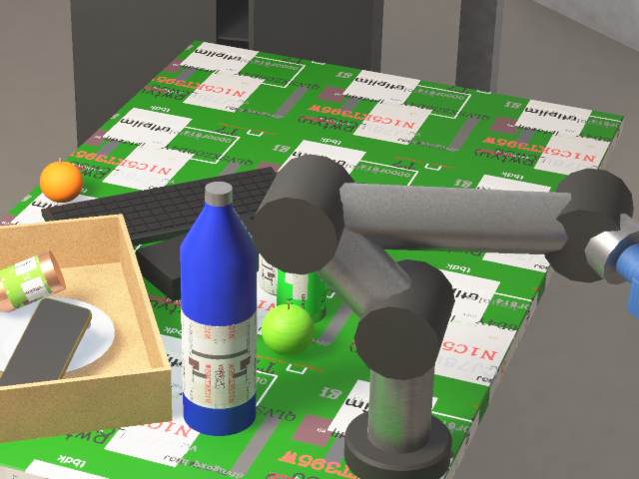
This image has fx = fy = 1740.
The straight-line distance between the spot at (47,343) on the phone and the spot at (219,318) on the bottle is 0.3 m.
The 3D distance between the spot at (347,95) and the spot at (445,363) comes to 0.8 m.
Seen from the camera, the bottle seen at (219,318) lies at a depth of 2 m.
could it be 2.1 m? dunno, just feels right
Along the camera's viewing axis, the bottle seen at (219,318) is 2 m out.
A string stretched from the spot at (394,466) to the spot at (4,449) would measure 0.5 m.
